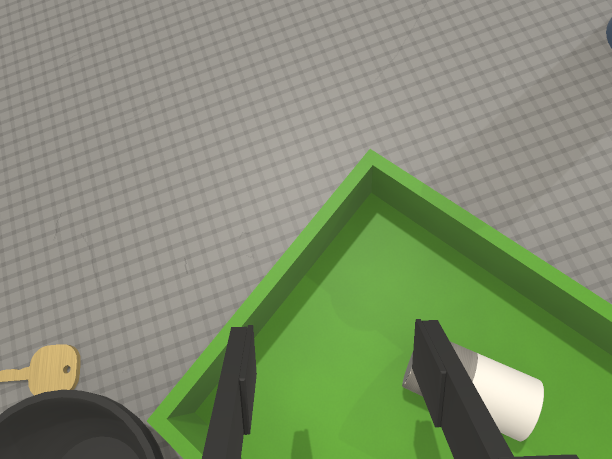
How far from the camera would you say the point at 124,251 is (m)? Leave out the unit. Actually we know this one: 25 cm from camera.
0.25
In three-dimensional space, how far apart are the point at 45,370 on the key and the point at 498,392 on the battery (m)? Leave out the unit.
0.214
